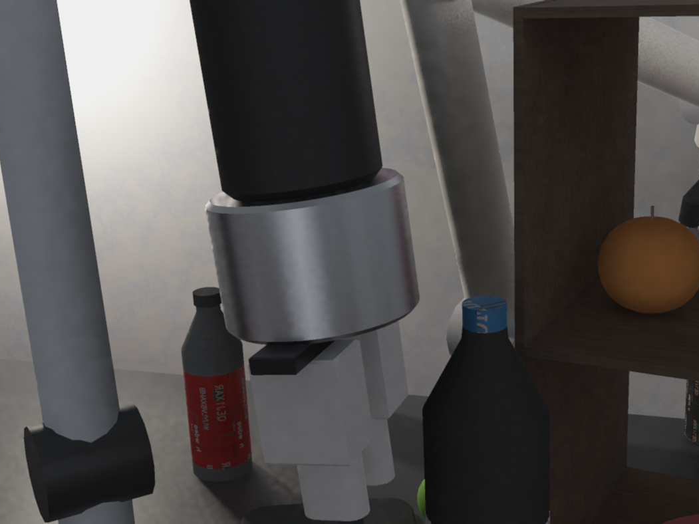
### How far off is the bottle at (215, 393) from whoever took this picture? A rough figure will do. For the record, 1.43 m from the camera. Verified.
That's 1.43 m.

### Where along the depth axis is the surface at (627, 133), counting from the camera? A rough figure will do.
Depth: 1.27 m.

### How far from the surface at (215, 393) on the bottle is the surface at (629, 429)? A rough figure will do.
0.6 m

